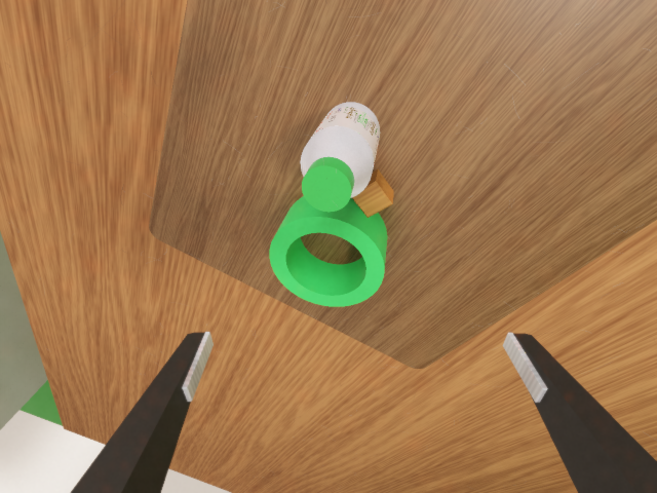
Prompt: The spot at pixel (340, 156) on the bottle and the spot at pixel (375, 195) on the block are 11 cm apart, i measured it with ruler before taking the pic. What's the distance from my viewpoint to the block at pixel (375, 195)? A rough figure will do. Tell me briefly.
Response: Depth: 35 cm.

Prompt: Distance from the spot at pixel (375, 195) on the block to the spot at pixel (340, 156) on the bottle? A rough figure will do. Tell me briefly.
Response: It's 11 cm, as stated.

